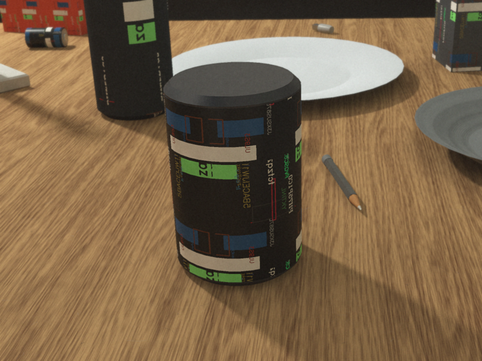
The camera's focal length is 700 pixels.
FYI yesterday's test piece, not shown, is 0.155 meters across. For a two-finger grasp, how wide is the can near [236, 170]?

0.071 meters or so.

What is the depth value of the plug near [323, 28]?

Somewhere near 0.948 meters.

